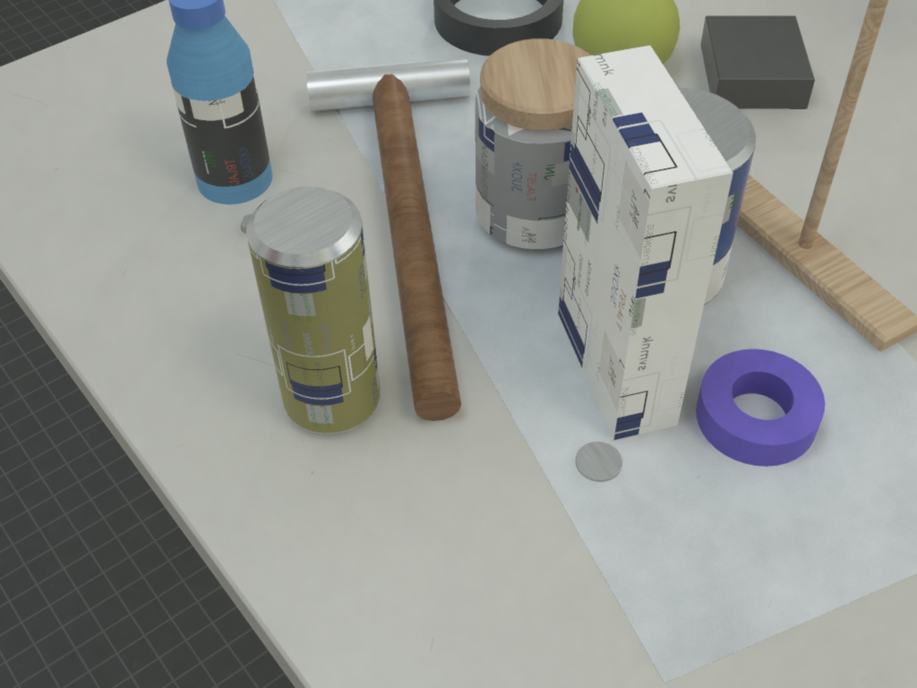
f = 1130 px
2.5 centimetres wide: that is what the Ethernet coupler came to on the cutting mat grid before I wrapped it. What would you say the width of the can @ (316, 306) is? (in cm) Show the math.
Distance ≈ 54.4 cm
Opposite edges: (265, 320), (369, 299)
Span in the image = √((369 - 265)² + (320 - 299)²) = 106 px
Real span = distance · span in the image / focal length = 54.4 · 106 / 1130 = 5.1 cm
